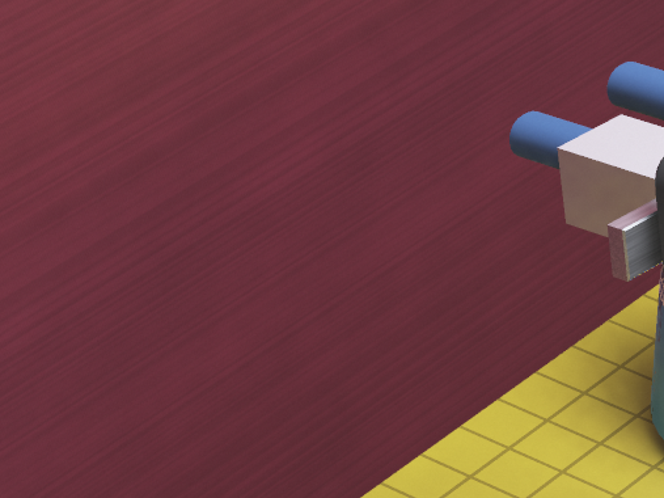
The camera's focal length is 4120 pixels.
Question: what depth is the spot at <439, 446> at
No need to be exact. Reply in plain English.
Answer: I'd estimate 4 ft.

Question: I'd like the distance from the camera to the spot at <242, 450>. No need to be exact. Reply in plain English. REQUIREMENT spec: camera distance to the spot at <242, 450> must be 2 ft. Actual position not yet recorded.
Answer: I'd say 5 ft.

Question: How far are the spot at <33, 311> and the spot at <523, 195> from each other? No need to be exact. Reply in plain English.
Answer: Estimated: 1 ft.

